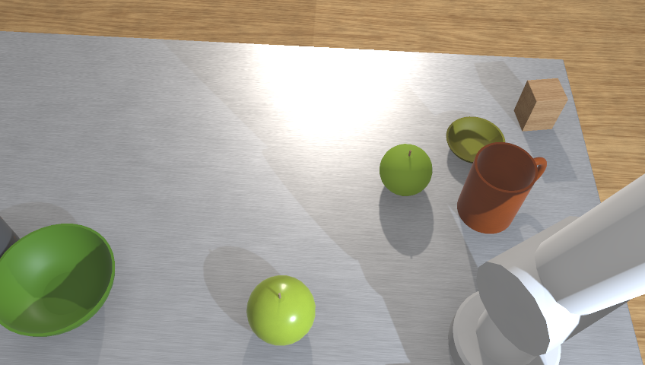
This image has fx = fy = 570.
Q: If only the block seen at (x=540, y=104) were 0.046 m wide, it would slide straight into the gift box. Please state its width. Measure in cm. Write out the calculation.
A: Depth ≈ 81.5 cm
Edge pixels: (516, 106), (566, 102)
Span in the image = sqrt((566 - 516)^2 + (106 - 102)^2) = 50 px
Real span = depth * span in the image / focal length = 81.5 * 50 / 570 = 7.1 cm
